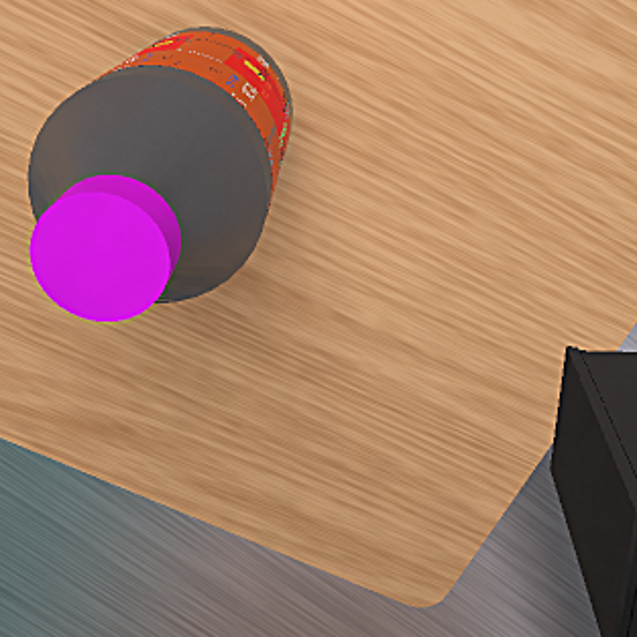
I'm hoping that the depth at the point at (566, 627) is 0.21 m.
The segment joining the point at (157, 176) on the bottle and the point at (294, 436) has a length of 0.206 m.
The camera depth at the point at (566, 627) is 0.425 m.
